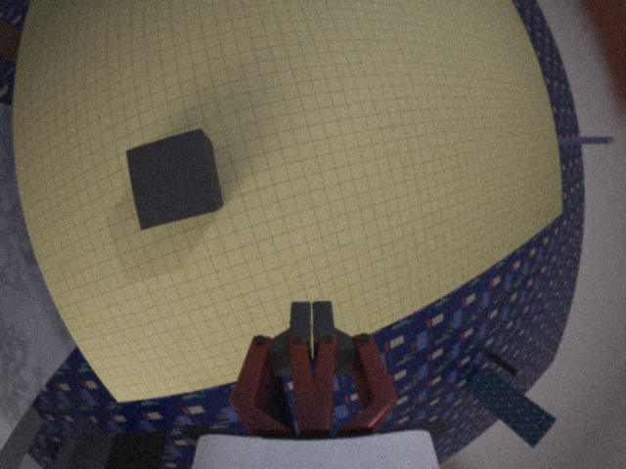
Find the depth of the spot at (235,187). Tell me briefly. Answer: 8.2 in or so.
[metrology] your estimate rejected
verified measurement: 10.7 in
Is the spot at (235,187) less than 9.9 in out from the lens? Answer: no
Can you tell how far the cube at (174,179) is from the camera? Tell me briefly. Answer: The depth is 7.4 in.
